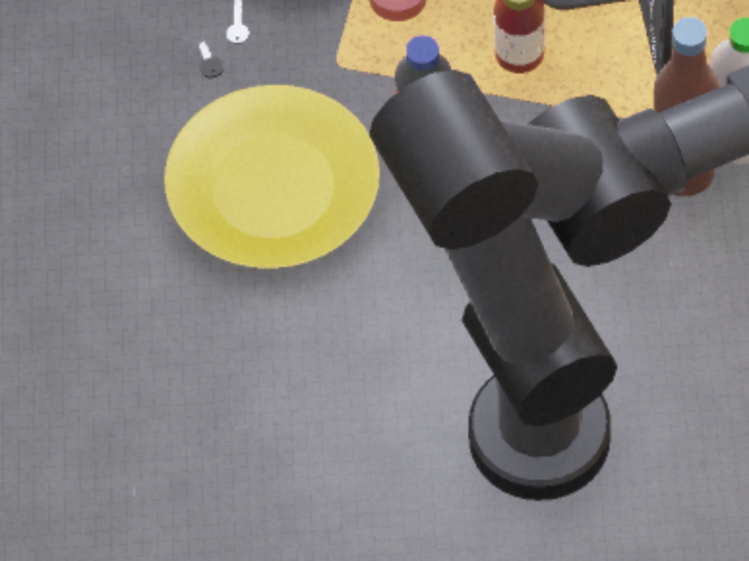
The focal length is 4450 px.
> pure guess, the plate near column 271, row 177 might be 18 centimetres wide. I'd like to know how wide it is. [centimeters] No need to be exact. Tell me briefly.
20 centimetres wide.
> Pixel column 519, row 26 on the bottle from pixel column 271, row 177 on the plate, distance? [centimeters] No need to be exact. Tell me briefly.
Close to 27 centimetres.
